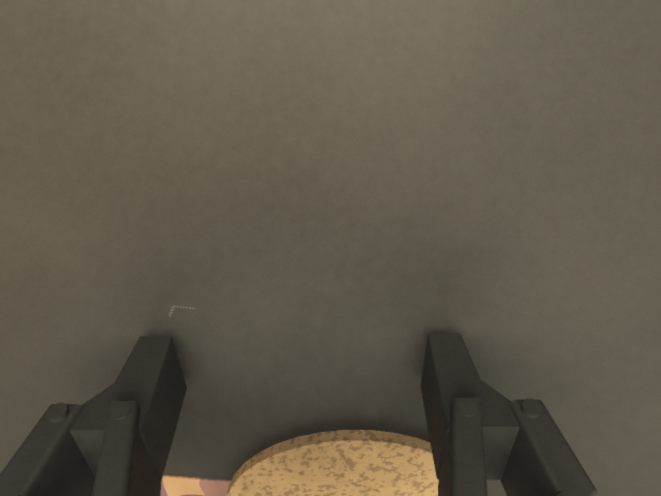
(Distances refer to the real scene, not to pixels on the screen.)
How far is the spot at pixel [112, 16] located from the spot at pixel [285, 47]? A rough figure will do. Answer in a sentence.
I'd say 3cm.
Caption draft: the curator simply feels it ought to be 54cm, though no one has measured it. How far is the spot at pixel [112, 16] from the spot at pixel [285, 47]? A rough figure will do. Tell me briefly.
3cm
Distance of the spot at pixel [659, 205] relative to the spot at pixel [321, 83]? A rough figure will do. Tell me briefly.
8cm or so.
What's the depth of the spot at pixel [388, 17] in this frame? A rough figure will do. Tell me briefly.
Somewhere near 10cm.
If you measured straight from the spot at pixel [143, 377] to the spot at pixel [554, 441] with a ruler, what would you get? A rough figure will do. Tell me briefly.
About 10cm, straight-line.
